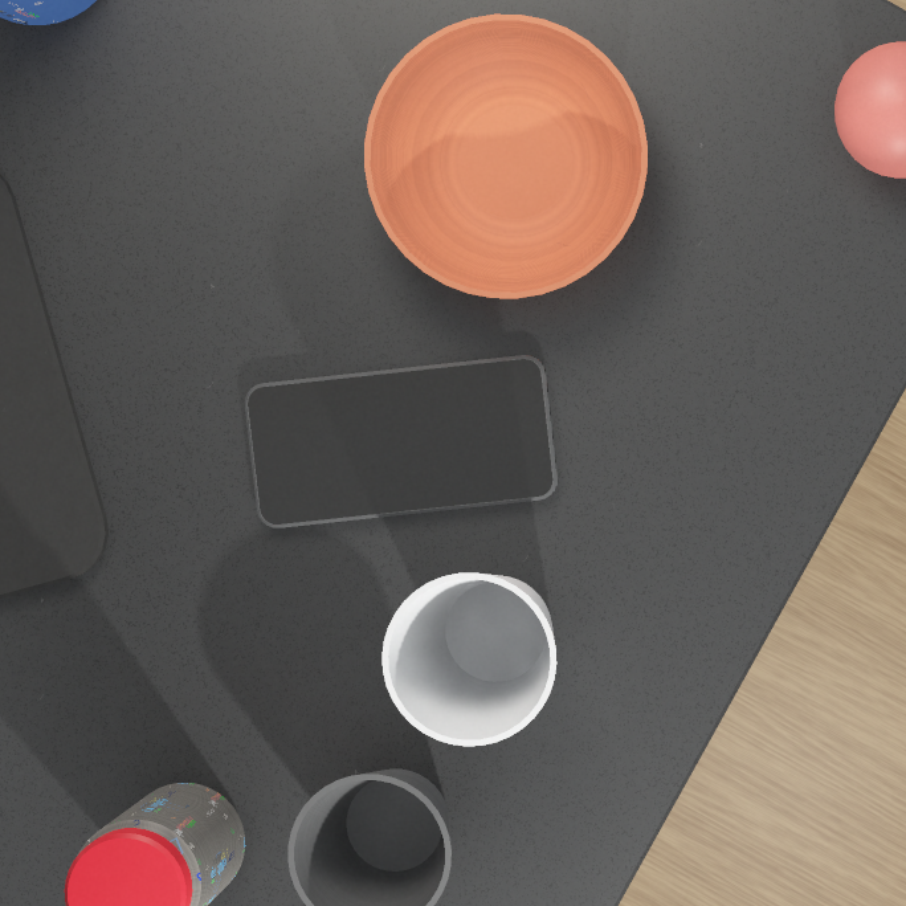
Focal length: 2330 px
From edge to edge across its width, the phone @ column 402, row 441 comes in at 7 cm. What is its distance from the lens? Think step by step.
Real size: about 7.0 cm, as given
Edges: (393, 370), (408, 512)
Apparent size = sqrt((408 - 393)^2 + (512 - 370)^2) = 143 px
Distance = focal length * real size / apparent size = 2330 * 7.0 / 143 = 114.1 cm
